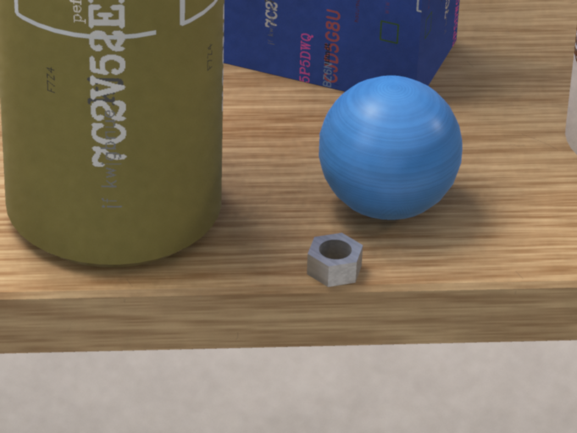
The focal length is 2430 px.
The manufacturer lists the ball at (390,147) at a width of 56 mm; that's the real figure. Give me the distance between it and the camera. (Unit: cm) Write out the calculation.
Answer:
True span = 5.6 cm (given)
Edges: (319, 144), (461, 150)
Span in pixels = √((461 − 319)² + (150 − 144)²) = 142 px
Depth = focal length × true span ÷ span in pixels = 2430 × 5.6 ÷ 142 = 95.8 cm
